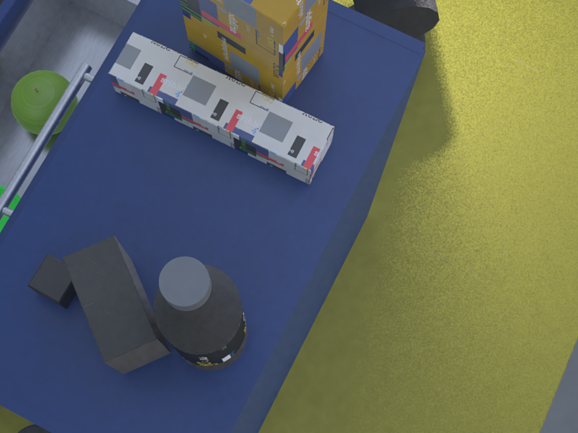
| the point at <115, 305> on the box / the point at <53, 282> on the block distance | 9 cm. |
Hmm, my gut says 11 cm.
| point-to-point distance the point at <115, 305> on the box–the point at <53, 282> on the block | 9 cm. |
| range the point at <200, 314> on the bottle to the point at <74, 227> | 25.2 cm. |
